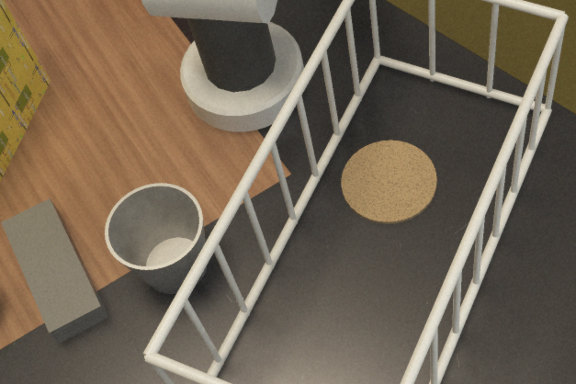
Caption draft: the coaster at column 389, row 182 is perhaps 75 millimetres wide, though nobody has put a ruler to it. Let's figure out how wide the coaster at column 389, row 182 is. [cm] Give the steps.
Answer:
Depth ≈ 88.5 cm
Opposite edges: (342, 182), (436, 182)
Span in pixels = 436 − 342 = 94 px
Focal length ≈ 940 px
Real span = depth × span in pixels / focal length = 88.5 × 94 / 940 = 8.8 cm
